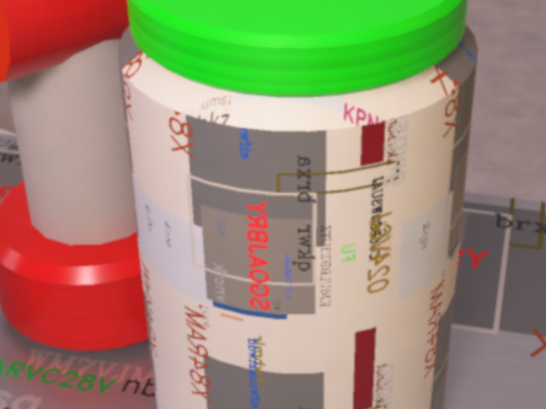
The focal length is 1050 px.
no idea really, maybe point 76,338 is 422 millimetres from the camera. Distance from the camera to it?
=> Along the camera's viewing axis, point 76,338 is 341 millimetres out.
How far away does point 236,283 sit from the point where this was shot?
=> Along the camera's viewing axis, point 236,283 is 254 millimetres out.
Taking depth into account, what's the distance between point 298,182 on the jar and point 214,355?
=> The segment joining point 298,182 on the jar and point 214,355 has a length of 61 millimetres.
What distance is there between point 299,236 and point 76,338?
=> Going straight from point 299,236 to point 76,338 covers 126 millimetres.
